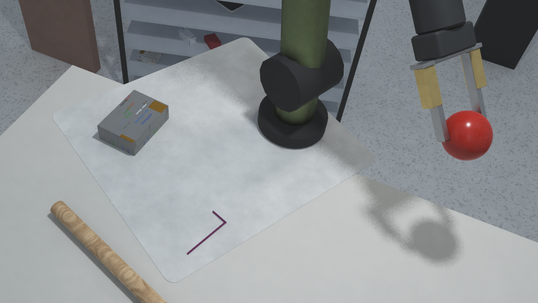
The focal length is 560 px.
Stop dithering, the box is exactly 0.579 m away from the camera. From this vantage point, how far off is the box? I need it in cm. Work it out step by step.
Distance = 57.9 cm (given)
So the depth is 57.9 cm.
